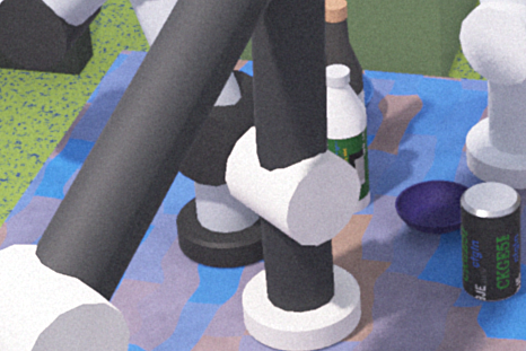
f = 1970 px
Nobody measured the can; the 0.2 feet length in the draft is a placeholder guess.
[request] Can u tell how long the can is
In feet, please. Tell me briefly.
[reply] About 0.4 feet.
